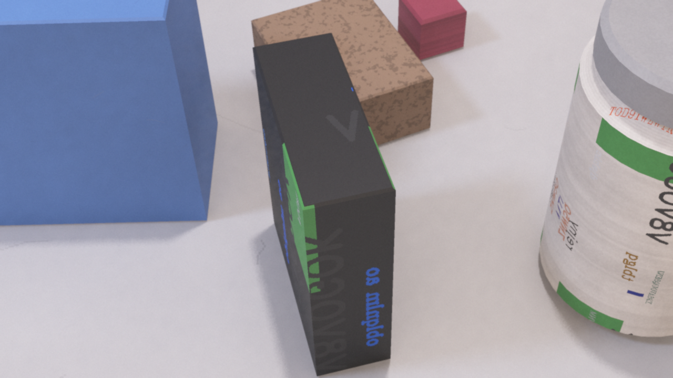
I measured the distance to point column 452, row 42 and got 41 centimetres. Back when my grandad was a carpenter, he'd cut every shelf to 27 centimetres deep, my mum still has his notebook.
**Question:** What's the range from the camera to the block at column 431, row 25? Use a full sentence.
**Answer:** The camera is separated from the block at column 431, row 25 by 39.8 centimetres.

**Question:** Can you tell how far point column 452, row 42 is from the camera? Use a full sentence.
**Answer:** In camera coordinates, point column 452, row 42 has a depth of 41 centimetres.

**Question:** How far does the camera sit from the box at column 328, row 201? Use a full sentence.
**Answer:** The box at column 328, row 201 is at a depth of 24.2 centimetres.

